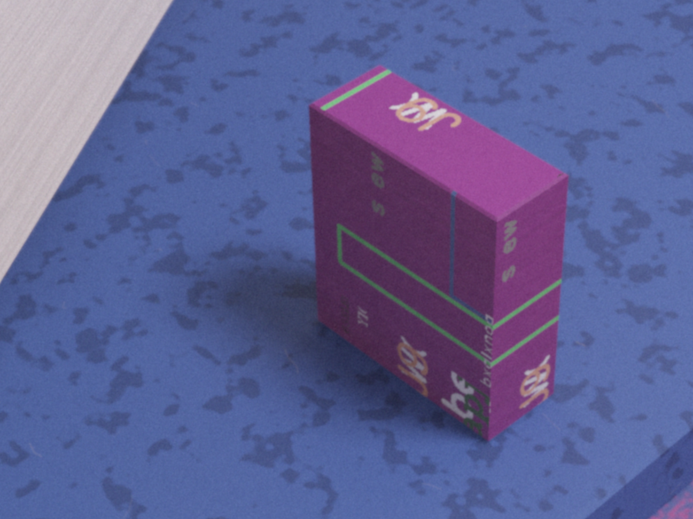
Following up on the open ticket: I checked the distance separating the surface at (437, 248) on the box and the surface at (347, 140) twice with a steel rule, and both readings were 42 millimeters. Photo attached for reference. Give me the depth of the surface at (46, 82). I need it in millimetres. The camera is 440 millimetres from the surface at (46, 82).
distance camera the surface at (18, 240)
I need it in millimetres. That's 438 millimetres.
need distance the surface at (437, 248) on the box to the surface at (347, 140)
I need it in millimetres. You said it's 42 millimetres.
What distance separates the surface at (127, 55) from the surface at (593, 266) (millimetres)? I get 208 millimetres.
